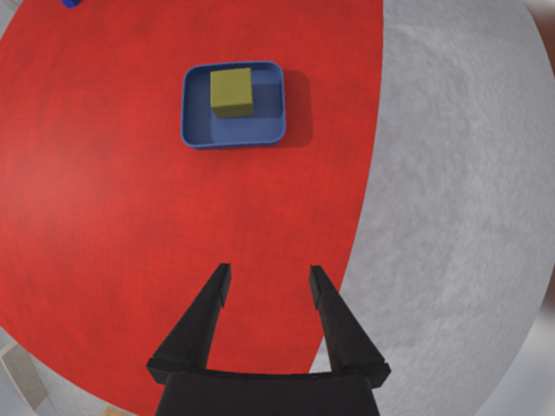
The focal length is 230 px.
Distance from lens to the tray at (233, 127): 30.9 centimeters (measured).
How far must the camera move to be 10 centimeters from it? 20.9 centimeters.
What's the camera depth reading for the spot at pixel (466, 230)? Around 123 centimeters.
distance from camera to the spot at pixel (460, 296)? Around 129.1 centimeters.
